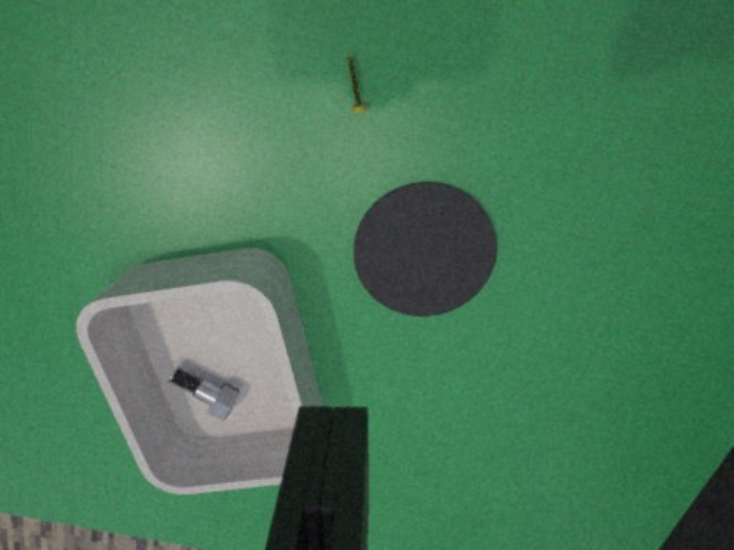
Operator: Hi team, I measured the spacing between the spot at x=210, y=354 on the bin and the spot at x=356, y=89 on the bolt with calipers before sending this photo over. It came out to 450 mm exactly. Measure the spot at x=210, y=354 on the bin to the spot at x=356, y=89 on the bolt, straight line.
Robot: 450 mm.
